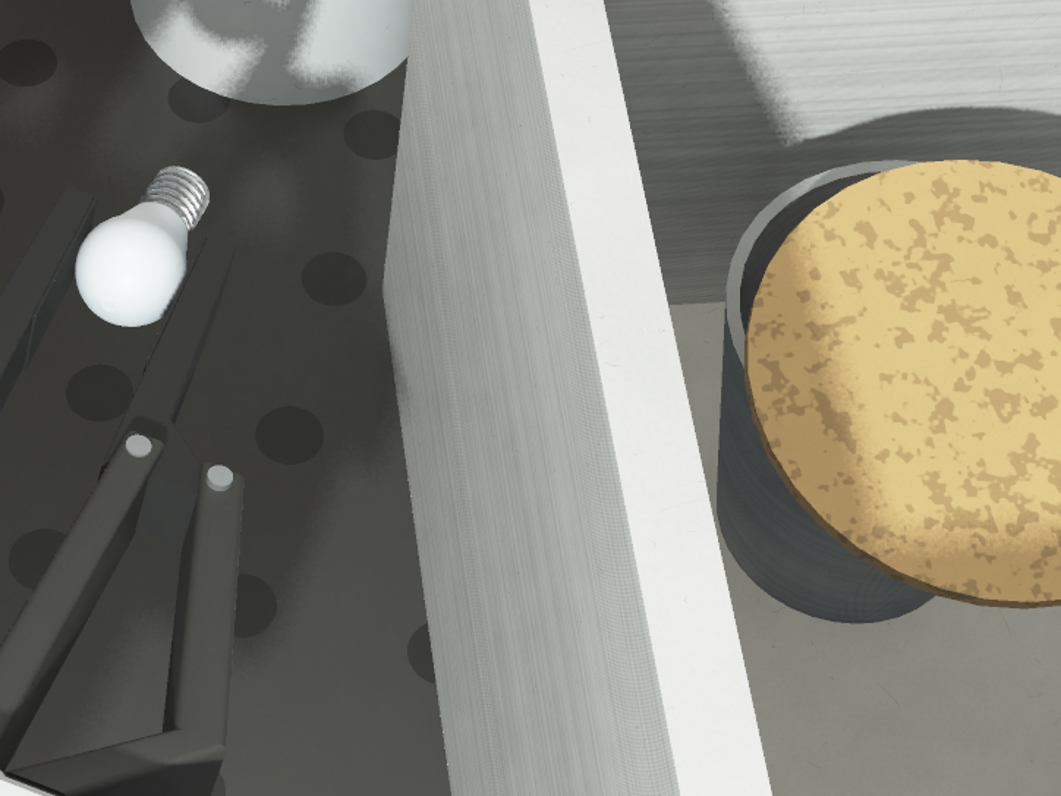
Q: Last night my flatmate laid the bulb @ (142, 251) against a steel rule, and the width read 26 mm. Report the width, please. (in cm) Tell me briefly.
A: The span of the bulb @ (142, 251) from edge to edge is 2.6 cm.
